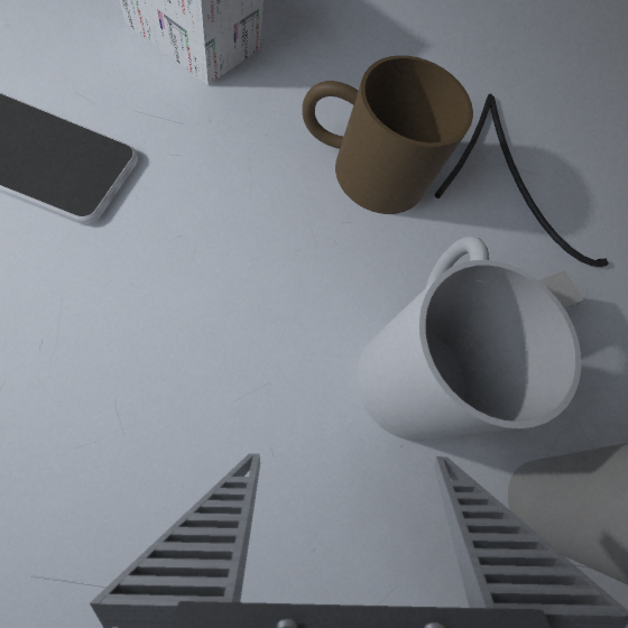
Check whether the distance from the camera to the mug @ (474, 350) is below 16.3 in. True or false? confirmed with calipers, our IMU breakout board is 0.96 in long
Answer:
True
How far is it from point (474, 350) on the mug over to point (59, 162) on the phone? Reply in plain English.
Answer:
Straight-line distance, point (474, 350) on the mug to point (59, 162) on the phone: 12.6 in.
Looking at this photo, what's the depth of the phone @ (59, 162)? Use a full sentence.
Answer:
The phone @ (59, 162) is at a depth of 11.4 in.
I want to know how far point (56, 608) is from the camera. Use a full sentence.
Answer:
The range from the camera to point (56, 608) is 8.3 in.
